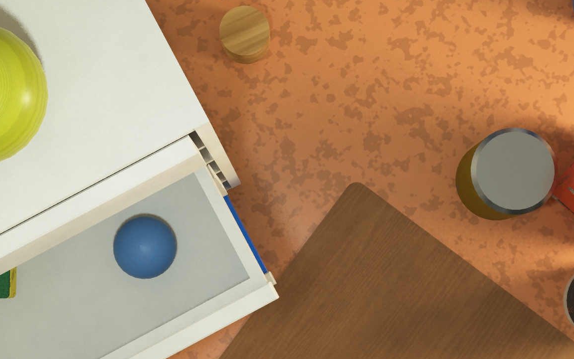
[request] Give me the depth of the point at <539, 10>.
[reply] 47.6 inches
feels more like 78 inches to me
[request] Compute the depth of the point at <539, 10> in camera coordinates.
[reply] 47.6 inches
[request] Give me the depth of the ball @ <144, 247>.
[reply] 33.8 inches
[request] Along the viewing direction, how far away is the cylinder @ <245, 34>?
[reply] 45.7 inches
